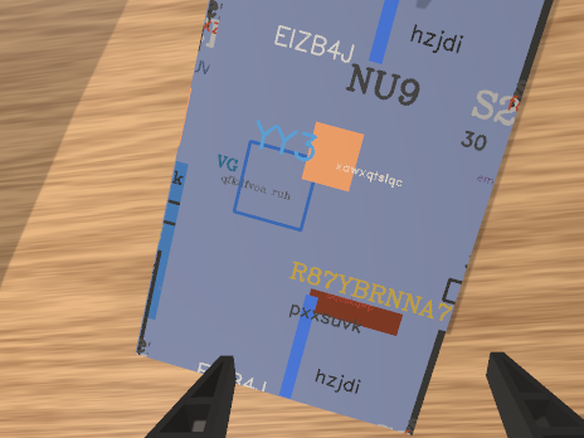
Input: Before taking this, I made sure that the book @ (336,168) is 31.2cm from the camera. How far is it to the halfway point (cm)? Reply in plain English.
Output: That comes to 15.6cm.
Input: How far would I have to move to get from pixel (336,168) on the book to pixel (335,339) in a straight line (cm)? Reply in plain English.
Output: In the real scene, pixel (336,168) on the book and pixel (335,339) are separated by 11.2cm, point to point.
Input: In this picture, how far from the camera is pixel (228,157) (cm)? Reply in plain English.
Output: The camera sees pixel (228,157) at a depth of 32.2cm.
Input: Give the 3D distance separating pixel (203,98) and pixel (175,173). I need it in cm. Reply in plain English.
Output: The distance from pixel (203,98) to pixel (175,173) is 5.1cm.
